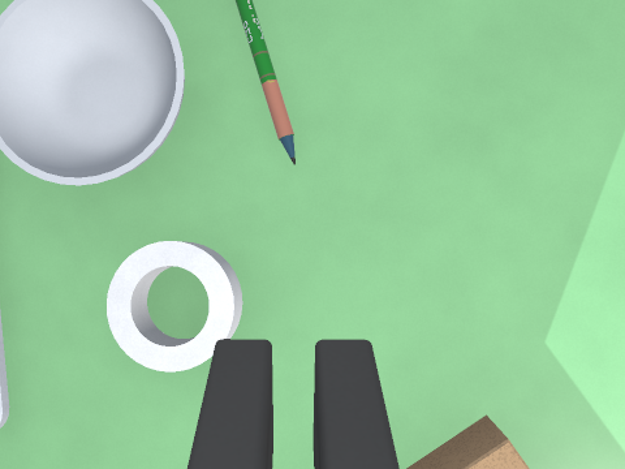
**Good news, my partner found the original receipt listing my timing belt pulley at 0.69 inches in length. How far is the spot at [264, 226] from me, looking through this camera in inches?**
I'd estimate 9.2 inches.

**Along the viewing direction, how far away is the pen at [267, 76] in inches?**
9 inches.

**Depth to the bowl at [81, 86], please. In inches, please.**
Approximately 9.3 inches.

